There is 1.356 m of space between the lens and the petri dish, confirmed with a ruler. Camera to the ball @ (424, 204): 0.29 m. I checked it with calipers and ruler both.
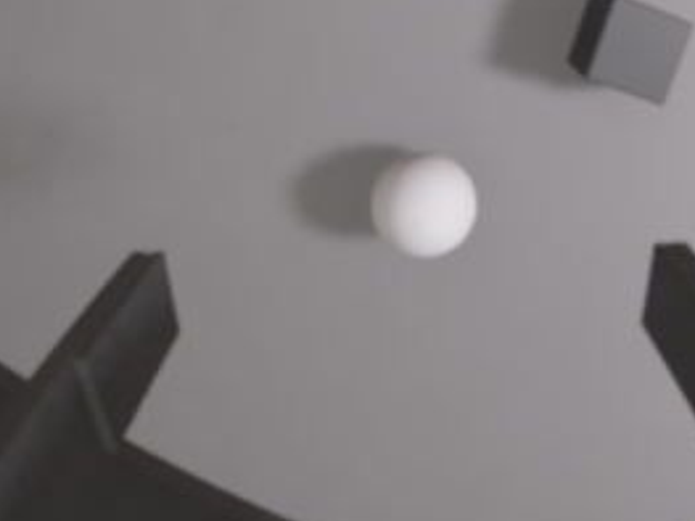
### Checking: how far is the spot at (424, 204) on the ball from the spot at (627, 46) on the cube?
It comes to 0.121 m.

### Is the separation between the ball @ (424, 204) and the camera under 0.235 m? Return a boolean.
False

